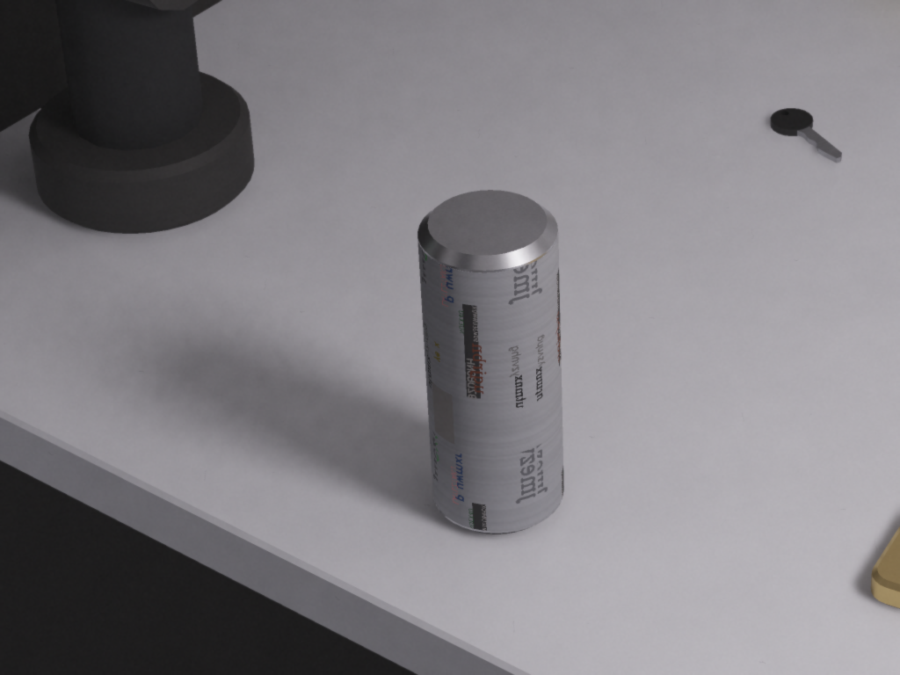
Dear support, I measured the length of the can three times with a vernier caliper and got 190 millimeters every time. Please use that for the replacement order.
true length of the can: 190 millimeters
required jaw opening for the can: 71 millimeters
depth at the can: 1336 millimeters
